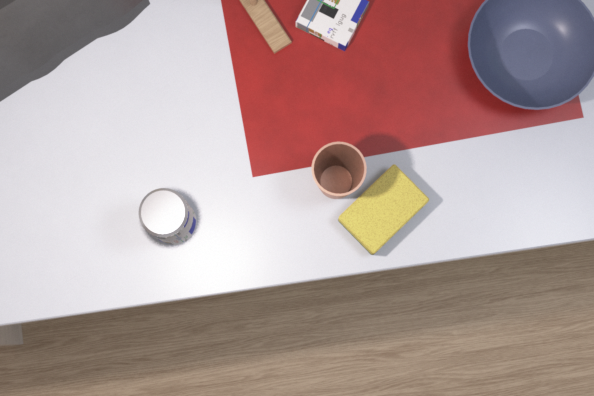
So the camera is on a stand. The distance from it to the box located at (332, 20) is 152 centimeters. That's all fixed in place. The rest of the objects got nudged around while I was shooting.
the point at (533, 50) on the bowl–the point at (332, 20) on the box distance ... 30 centimeters
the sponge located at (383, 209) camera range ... 147 centimeters
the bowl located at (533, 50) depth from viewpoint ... 154 centimeters
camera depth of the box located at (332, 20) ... 152 centimeters
